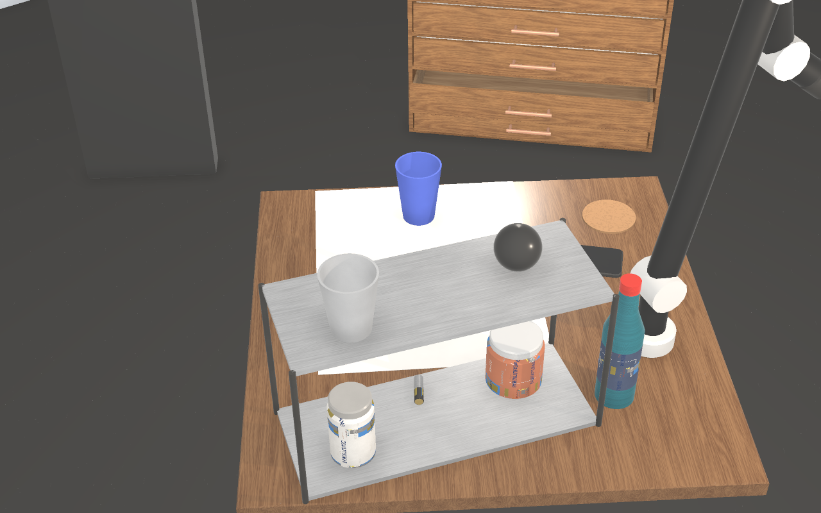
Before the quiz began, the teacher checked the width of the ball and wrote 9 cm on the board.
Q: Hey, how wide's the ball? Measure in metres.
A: 0.09 m
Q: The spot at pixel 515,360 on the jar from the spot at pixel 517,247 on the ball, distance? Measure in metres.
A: 0.3 m
